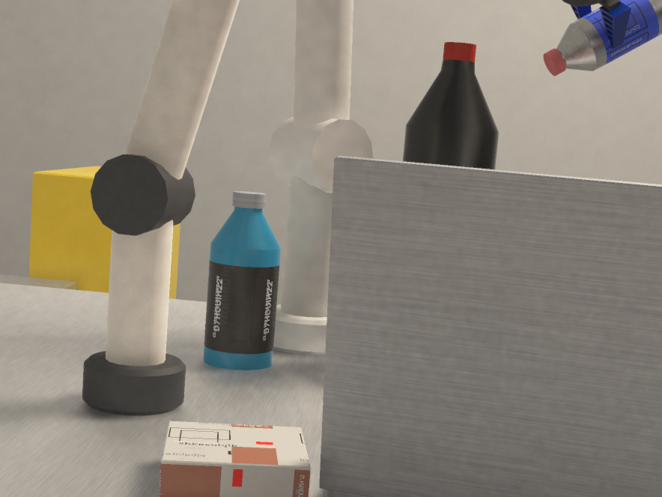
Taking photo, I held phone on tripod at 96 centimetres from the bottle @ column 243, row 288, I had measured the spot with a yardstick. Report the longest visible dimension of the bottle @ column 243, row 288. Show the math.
Distance from the camera = 96.0 cm (from the question)
Opposite edges: (237, 369), (249, 192)
Apparent size = √((249 - 237)² + (369 - 192)²) = 177 px
Focal length ≈ 1060 px
Actual size = distance from the camera · apparent size / focal length = 96.0 · 177 / 1060 = 16.0 cm
